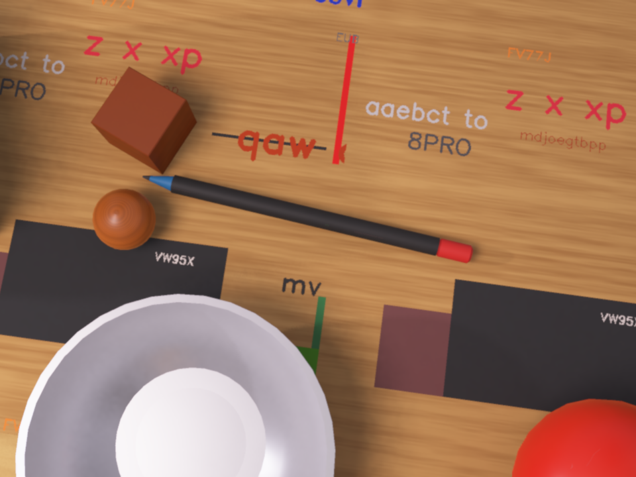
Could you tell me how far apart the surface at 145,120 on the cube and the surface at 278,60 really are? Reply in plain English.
Roughly 72 millimeters.
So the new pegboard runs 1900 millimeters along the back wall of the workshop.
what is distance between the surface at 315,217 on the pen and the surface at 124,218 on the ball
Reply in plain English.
That's roughly 80 millimeters.
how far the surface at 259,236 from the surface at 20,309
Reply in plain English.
108 millimeters or so.
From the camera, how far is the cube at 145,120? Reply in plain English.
298 millimeters or so.
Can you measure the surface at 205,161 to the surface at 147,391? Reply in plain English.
Around 103 millimeters, point to point.
